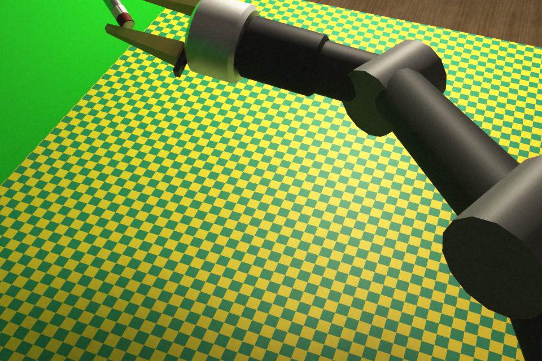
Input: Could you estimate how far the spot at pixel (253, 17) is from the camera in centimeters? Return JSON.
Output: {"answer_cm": 58.2}
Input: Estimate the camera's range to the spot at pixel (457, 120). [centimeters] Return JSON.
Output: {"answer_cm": 43.1}
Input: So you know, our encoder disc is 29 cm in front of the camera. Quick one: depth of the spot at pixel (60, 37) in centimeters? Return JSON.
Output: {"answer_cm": 77}
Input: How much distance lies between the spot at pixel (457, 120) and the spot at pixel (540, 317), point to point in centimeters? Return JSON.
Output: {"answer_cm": 14.9}
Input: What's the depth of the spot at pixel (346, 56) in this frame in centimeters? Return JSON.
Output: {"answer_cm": 55.2}
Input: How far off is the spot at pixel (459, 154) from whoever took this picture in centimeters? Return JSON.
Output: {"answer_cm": 39.6}
